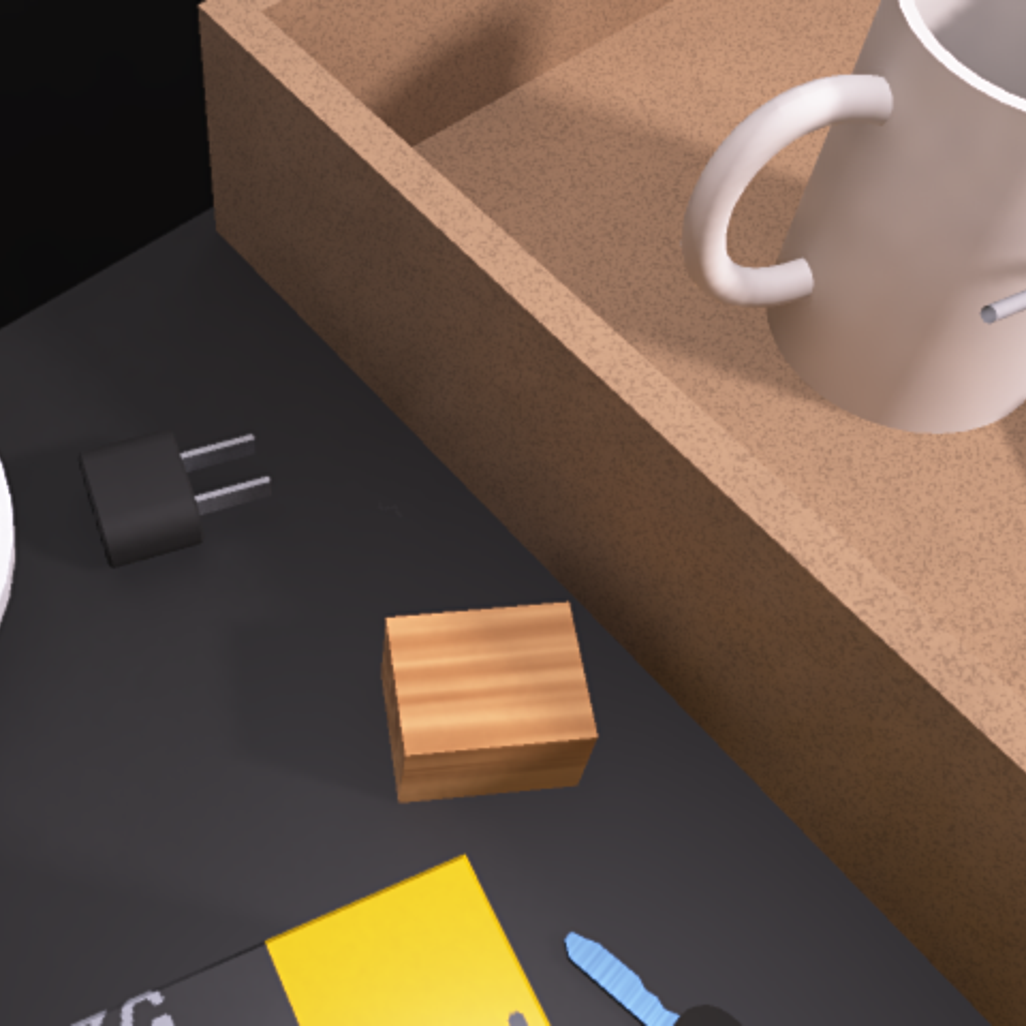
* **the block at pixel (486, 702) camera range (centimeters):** 30
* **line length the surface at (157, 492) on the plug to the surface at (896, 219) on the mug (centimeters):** 17
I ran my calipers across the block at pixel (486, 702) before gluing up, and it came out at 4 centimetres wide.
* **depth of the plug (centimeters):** 32
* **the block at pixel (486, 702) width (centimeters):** 4
